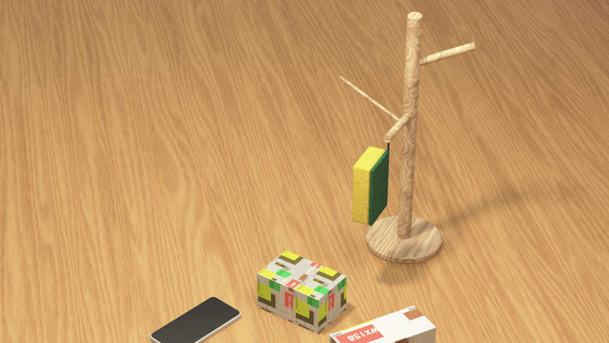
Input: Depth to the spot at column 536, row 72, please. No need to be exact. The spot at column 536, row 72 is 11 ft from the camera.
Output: 11 ft
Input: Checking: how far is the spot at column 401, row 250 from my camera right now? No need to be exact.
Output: 9 ft
